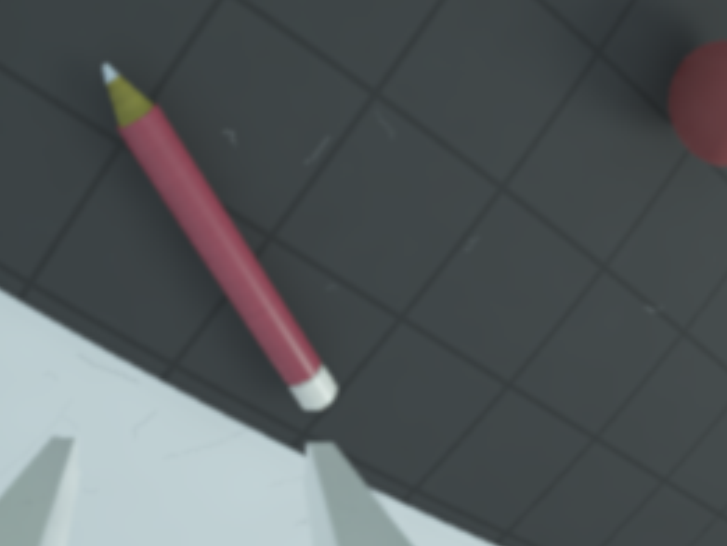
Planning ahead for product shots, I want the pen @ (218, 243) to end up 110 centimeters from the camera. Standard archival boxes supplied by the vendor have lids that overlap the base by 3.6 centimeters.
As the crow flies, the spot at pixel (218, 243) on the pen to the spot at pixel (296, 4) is 6 centimeters.
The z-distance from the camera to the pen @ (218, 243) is 19 centimeters.
